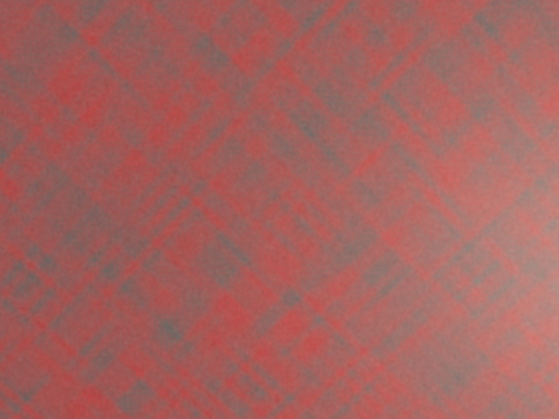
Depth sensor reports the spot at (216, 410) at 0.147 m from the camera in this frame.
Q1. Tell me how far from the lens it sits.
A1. 0.147 m

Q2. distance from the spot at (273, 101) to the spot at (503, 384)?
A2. 0.096 m

